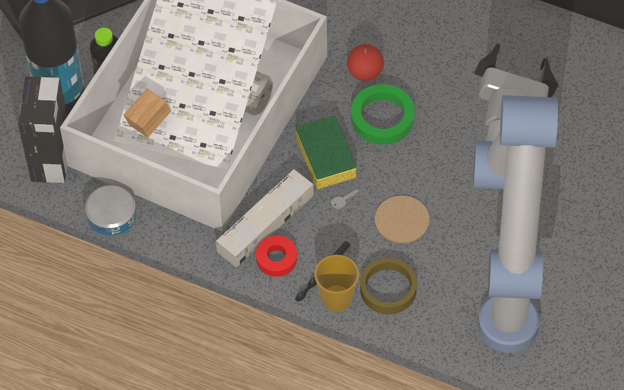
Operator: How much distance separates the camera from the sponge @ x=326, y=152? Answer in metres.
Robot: ~3.71 m.
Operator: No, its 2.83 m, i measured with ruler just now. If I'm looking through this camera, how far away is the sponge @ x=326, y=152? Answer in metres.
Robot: 2.83 m.
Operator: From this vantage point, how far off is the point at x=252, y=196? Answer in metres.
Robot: ~2.83 m.
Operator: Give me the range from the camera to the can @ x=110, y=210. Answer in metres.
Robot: ~2.79 m.
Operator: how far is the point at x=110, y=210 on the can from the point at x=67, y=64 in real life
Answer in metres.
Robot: ~0.2 m.
